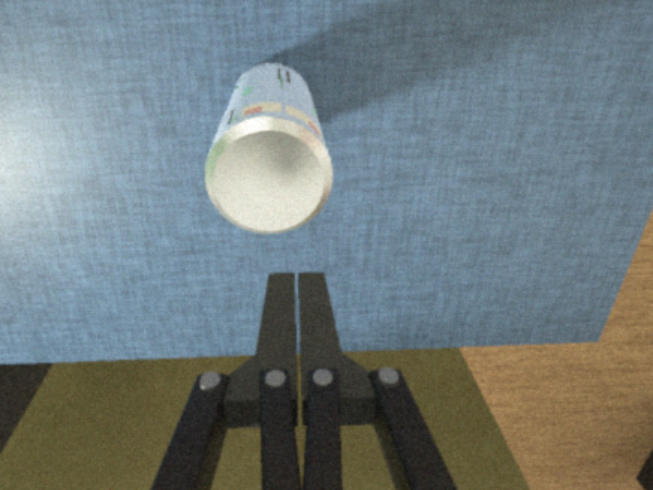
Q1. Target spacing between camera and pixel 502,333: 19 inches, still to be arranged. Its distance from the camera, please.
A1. Maybe 16.8 inches.

